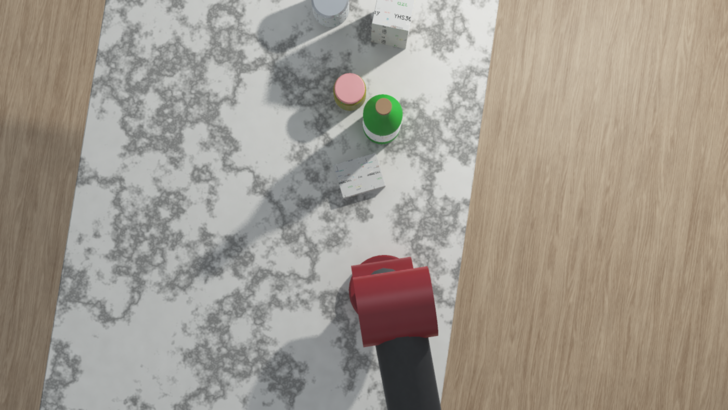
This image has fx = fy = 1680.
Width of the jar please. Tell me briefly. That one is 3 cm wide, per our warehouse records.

3 cm wide.

